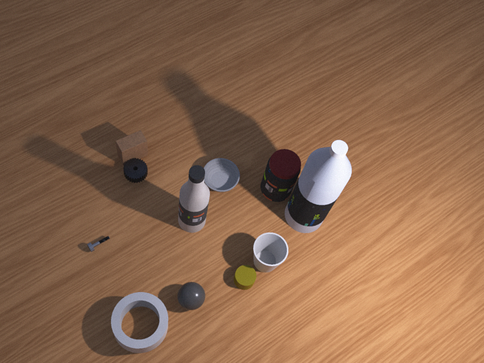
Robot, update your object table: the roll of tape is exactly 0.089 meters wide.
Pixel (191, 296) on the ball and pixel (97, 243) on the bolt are 0.193 meters apart.
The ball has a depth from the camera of 0.979 meters.
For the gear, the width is 0.042 meters.
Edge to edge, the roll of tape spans 0.089 meters.
